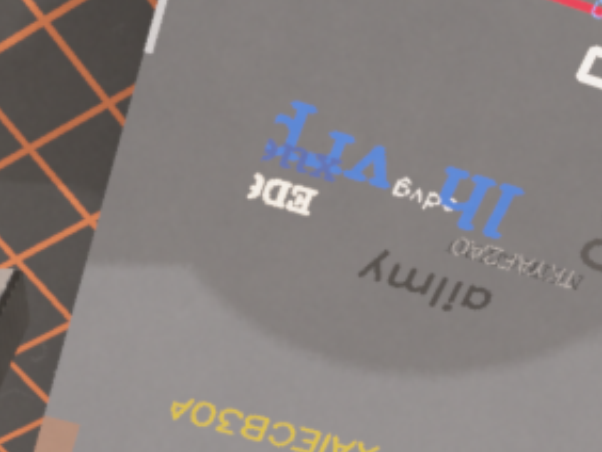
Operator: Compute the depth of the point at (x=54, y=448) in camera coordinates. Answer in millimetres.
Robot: That's 189 millimetres.
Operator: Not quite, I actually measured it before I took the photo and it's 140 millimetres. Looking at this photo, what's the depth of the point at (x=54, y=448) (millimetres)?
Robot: No need to estimate: it's 140 millimetres.
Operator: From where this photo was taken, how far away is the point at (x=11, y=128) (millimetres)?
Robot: It's 130 millimetres away.
